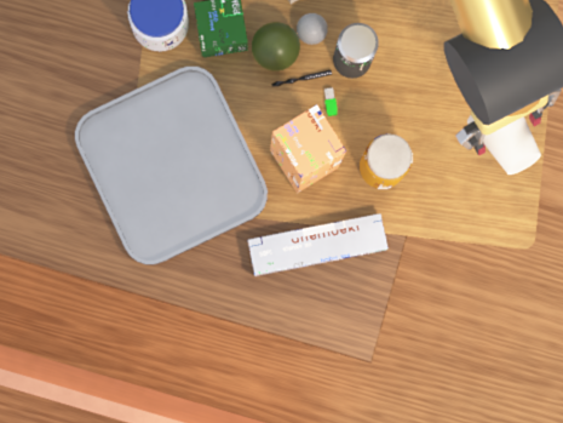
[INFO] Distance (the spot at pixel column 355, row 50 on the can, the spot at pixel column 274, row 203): 0.25 m
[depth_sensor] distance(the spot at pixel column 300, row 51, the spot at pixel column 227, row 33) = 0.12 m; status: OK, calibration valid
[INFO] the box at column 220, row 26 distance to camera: 2.22 m
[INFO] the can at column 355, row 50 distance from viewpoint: 2.16 m
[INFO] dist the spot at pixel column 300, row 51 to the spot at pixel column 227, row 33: 0.12 m
